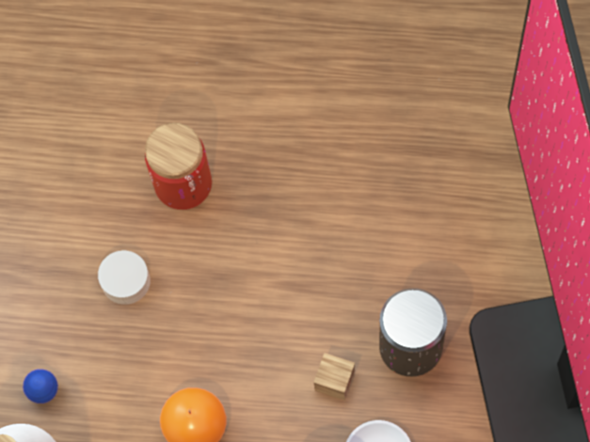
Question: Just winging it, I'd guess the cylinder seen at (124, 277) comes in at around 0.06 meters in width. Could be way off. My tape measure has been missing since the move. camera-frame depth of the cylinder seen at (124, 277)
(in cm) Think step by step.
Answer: Physical span: about 5.7 cm
Edges: (102, 288), (146, 266)
Apparent span = sqrt((146 - 102)^2 + (288 - 266)^2) = 49 px
Focal length: about 1640 px
Depth = focal length * physical span / apparent span = 1640 * 5.7 / 49 = 190.8 cm
